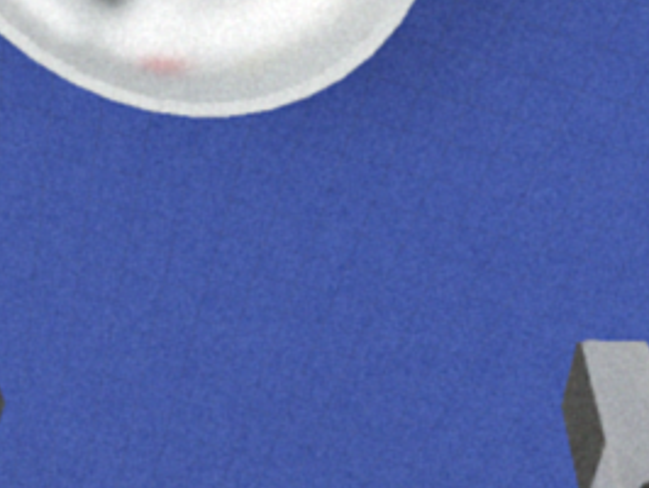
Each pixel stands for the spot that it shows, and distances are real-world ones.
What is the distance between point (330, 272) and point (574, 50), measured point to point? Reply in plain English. It's about 0.089 m.
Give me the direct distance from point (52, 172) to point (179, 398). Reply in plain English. That's roughly 0.091 m.
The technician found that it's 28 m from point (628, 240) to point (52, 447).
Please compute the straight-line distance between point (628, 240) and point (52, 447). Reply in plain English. Roughly 0.202 m. The 28 m figure must have the wrong number or unit.
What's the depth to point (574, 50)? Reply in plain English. Estimated at 0.198 m.
